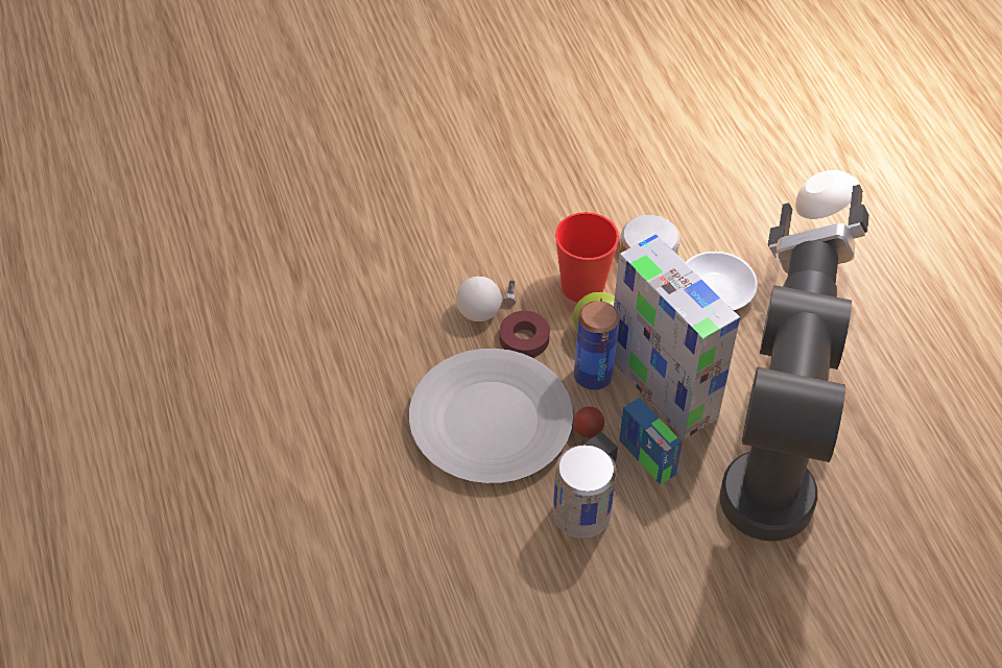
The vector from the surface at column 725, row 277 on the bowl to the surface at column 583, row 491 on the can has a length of 49cm.
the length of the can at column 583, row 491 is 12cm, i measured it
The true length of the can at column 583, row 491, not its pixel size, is 12cm.
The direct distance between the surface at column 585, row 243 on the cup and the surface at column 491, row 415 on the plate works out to 29cm.
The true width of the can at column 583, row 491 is 7cm.
